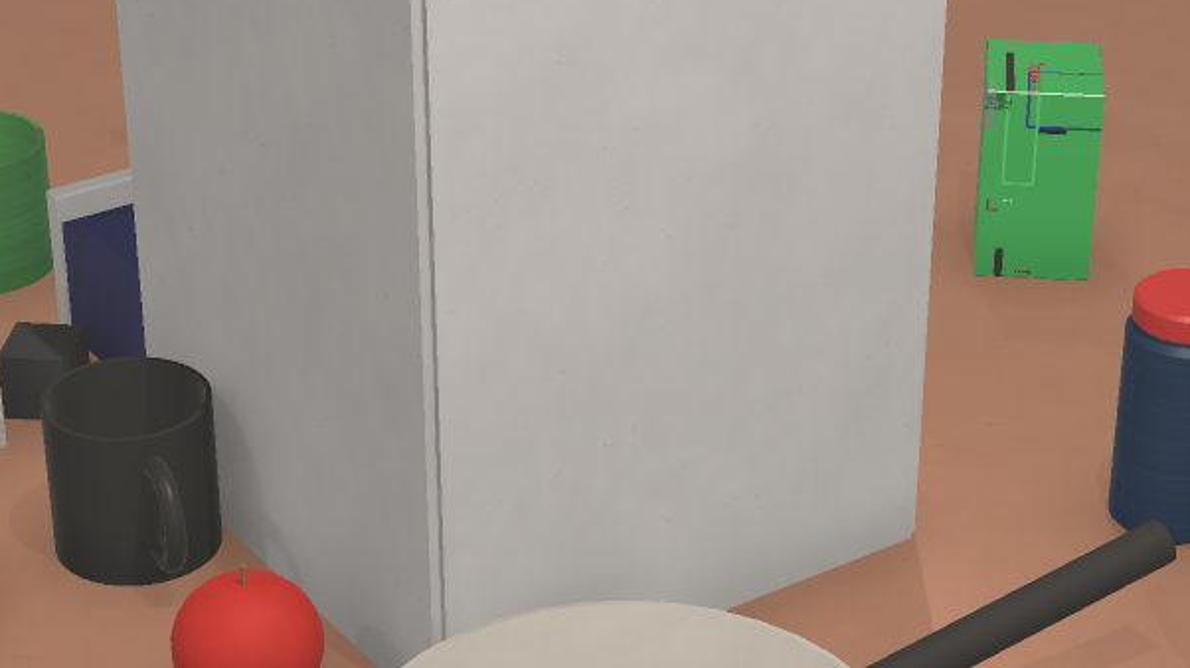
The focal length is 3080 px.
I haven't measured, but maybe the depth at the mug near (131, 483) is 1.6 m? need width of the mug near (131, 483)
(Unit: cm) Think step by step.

Distance ≈ 149.1 cm
Edge pixels: (47, 480), (216, 462)
Span in pixels = √((216 - 47)² + (480 - 462)²) = 170 px
Real span = distance · span in pixels / focal length = 149.1 · 170 / 3080 = 8.2 cm
